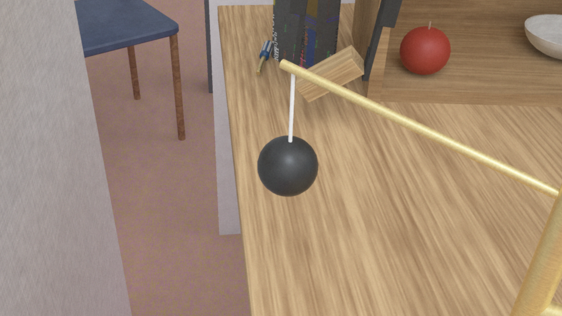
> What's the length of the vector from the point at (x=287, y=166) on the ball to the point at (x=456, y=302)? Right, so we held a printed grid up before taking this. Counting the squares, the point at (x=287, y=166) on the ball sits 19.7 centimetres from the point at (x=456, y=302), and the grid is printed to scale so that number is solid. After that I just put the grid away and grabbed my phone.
19.7 centimetres
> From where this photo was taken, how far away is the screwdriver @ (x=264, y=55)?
approx. 74 centimetres
